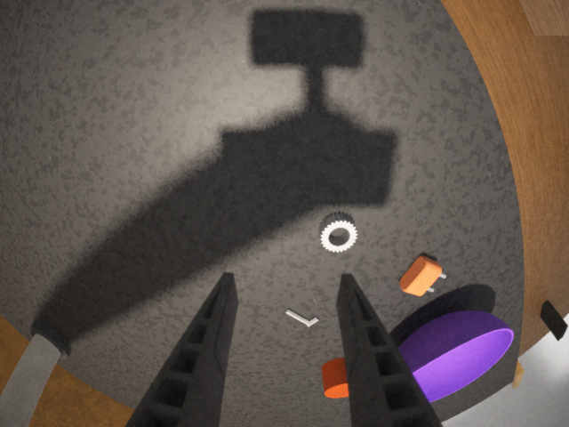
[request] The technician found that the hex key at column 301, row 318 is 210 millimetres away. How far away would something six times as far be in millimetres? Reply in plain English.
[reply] Going by the figure you gave, it's 1260 millimetres.
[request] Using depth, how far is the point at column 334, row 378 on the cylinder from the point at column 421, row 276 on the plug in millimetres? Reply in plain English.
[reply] It comes to 147 millimetres.
